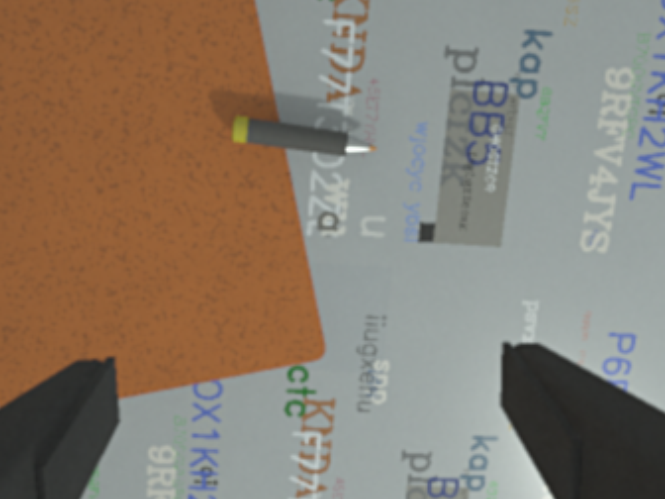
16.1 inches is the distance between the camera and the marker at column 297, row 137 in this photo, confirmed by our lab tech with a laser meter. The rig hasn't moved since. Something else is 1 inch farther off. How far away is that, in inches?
17.1
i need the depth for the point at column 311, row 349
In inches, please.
19.2
